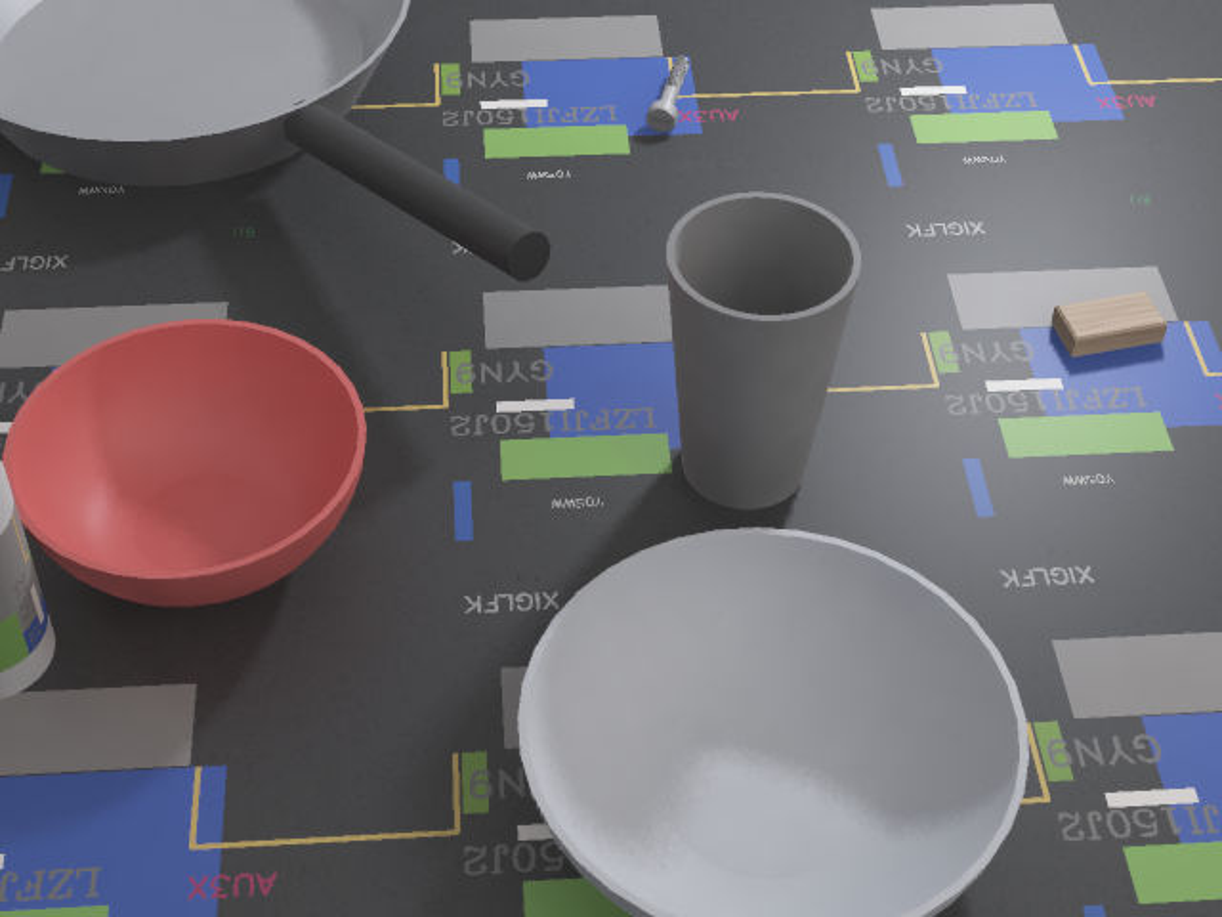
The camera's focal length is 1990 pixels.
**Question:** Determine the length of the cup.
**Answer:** 127 millimetres

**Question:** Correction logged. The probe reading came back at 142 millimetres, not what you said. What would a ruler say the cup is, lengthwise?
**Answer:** 142 millimetres

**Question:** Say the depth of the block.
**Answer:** 972 millimetres

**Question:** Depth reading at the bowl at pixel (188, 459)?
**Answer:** 911 millimetres

